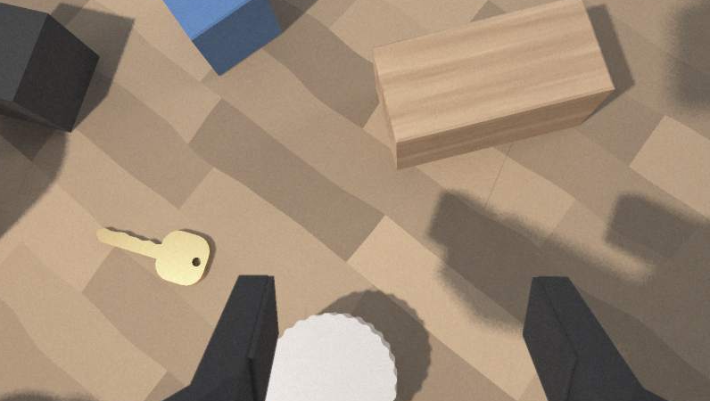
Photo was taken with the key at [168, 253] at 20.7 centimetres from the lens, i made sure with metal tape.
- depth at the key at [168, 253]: 20.7 centimetres.
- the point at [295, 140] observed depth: 21.5 centimetres.
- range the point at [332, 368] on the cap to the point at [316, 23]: 13.7 centimetres.
